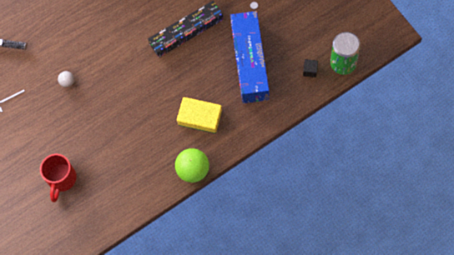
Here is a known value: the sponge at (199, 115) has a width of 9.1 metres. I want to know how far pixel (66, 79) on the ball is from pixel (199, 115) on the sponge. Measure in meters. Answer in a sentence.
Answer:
It's about 0.35 metres.
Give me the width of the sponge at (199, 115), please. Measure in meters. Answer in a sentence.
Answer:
About 0.07 metres, going by the photo. Is 9.1 metres a typo?
